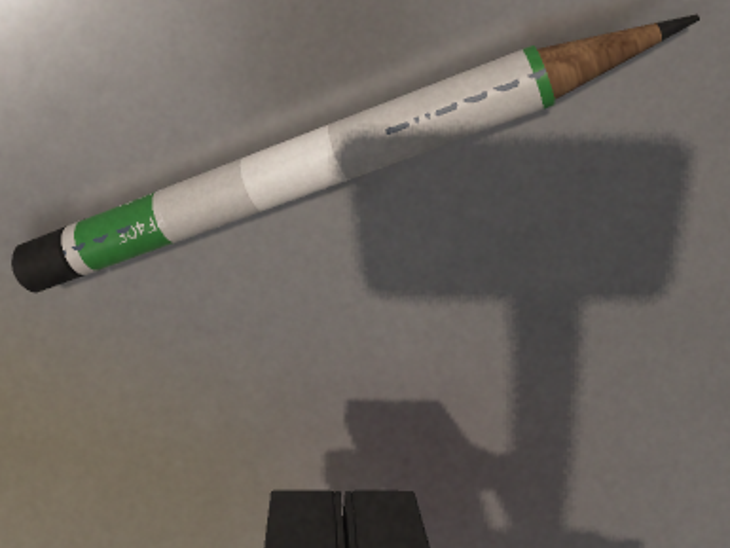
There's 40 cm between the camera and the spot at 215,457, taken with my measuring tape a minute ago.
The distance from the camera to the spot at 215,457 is 40 cm.
